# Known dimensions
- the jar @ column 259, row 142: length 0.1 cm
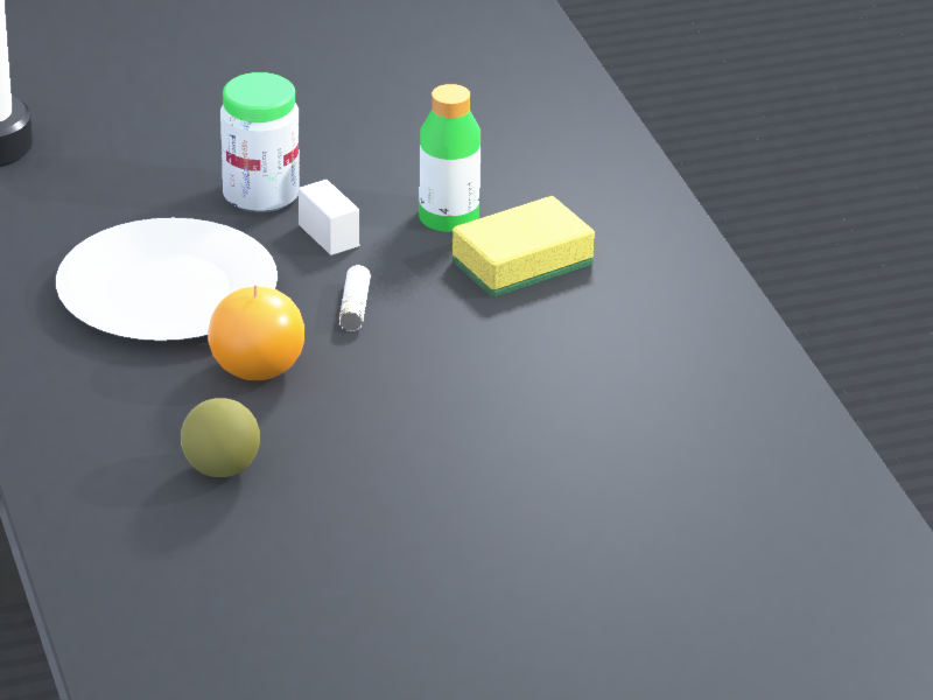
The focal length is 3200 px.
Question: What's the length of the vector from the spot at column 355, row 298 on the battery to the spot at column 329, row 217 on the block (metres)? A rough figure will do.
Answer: about 0.1 metres

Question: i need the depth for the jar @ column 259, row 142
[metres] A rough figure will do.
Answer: about 2.5 metres

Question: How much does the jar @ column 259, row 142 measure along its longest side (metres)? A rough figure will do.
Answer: Roughly 0.1 metres. The 0.1 cm figure must have the wrong number or unit.

